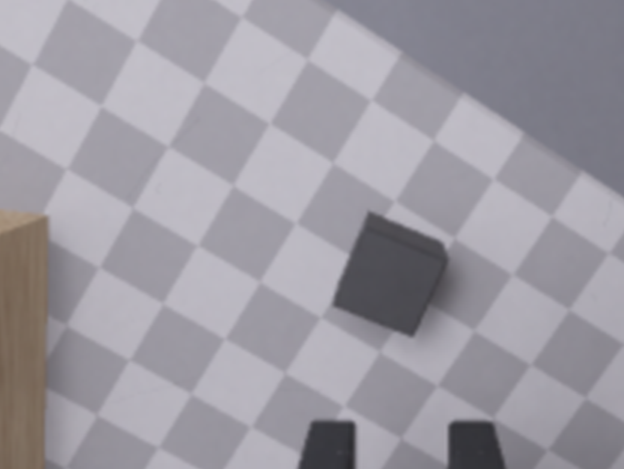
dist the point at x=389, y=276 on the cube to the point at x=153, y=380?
Approx. 93 mm.

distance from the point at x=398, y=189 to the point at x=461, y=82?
Approx. 928 mm.

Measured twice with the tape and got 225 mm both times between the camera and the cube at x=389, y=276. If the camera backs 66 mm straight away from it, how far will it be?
291 mm.

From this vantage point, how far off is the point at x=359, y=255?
Approx. 225 mm.

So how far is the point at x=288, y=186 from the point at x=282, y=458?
Approx. 103 mm.

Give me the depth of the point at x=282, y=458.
Approx. 274 mm.

